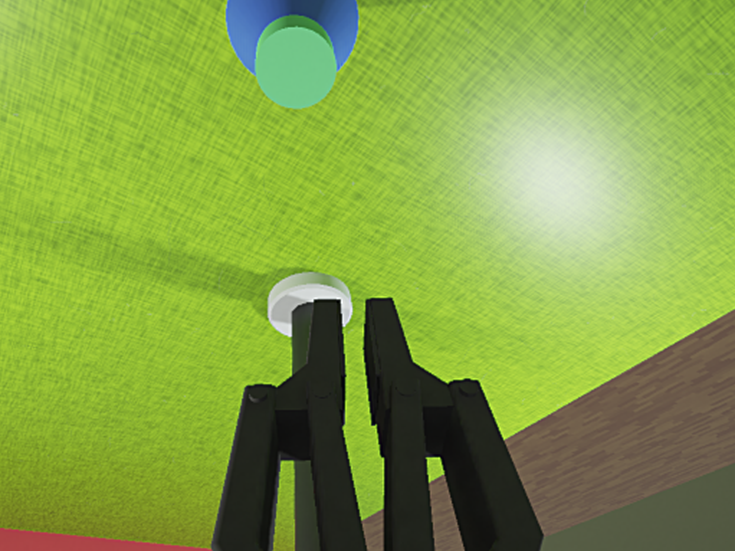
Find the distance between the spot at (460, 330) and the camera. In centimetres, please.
The camera sees the spot at (460, 330) at a depth of 58.8 centimeters.
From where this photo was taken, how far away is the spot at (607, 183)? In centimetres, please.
The distance between the lens and the spot at (607, 183) is 45.4 centimeters.
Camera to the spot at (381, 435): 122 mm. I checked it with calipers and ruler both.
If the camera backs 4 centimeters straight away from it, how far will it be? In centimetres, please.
Going by the figure you gave, it's 16.2 centimeters.
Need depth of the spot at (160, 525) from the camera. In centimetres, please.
The spot at (160, 525) is at a depth of 94 centimeters.
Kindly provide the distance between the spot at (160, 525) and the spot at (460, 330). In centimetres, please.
Measured in 3D, the distance from the spot at (160, 525) to the spot at (460, 330) is 77.7 centimeters.
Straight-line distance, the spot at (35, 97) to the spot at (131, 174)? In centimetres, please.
Straight-line distance, the spot at (35, 97) to the spot at (131, 174): 8.4 centimeters.
